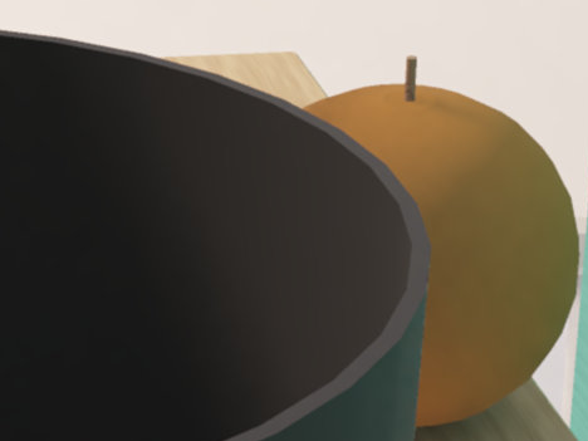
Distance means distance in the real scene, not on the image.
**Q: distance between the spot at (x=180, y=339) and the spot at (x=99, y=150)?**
The spot at (x=180, y=339) and the spot at (x=99, y=150) are 0.039 m apart.

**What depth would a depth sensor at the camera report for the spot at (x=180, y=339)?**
The spot at (x=180, y=339) has a depth from the camera of 0.494 m.

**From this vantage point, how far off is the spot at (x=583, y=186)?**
The range from the camera to the spot at (x=583, y=186) is 1.269 m.

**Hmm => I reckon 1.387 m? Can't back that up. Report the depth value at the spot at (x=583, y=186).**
The spot at (x=583, y=186) sits 1.269 m from the camera.

